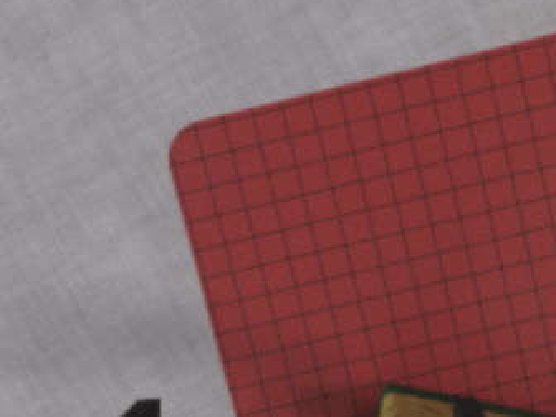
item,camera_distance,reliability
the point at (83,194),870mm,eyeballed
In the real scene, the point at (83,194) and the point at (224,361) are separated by 62mm, point to point.
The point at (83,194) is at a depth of 163mm.
